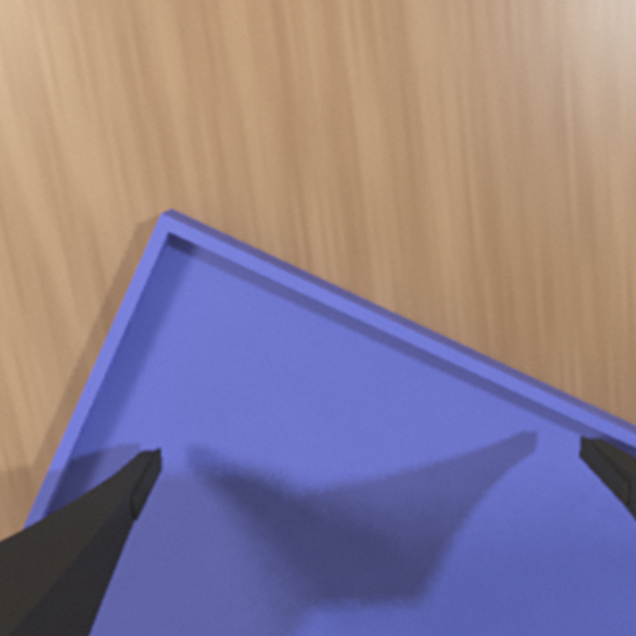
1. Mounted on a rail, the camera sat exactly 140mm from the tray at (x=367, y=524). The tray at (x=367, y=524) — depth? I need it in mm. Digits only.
140
